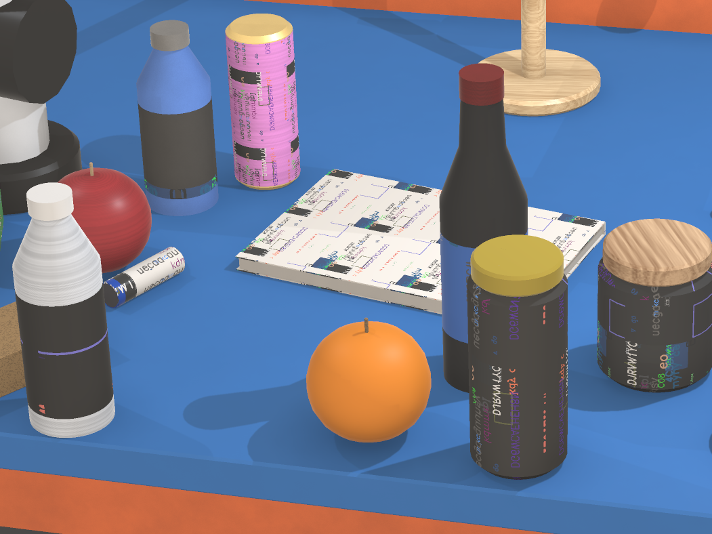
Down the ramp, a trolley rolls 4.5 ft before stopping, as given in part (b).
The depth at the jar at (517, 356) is 5.5 ft.
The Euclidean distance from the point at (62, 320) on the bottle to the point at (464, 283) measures 0.9 ft.
